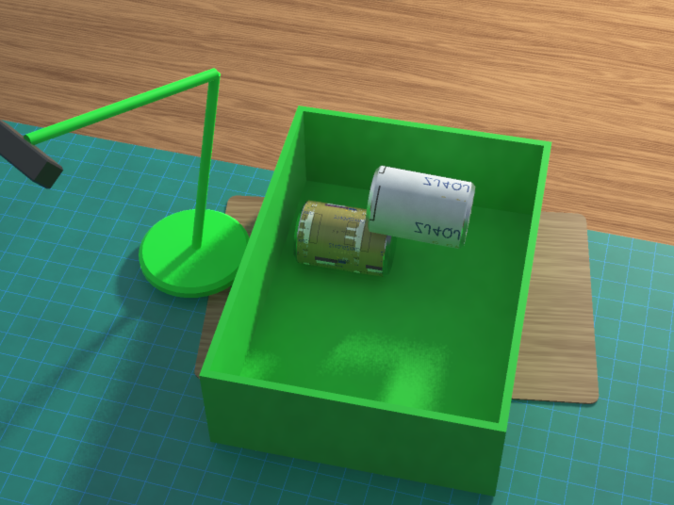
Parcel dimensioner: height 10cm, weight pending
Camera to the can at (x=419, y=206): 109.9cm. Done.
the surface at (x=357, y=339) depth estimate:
114.5cm.
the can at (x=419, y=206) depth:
109.9cm.
